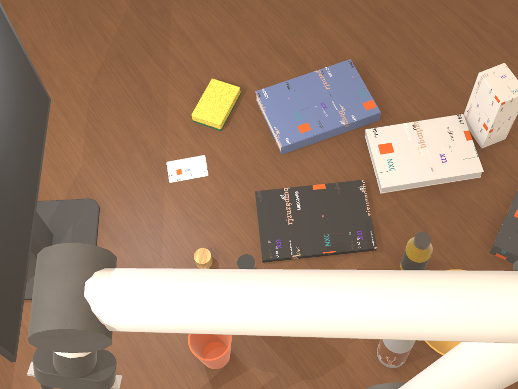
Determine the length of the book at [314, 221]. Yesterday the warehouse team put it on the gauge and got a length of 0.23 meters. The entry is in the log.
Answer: Using the given value, 0.23 meters.
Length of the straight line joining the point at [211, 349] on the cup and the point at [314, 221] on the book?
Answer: I get 0.33 meters.
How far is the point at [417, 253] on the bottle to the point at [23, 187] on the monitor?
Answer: It comes to 0.73 meters.
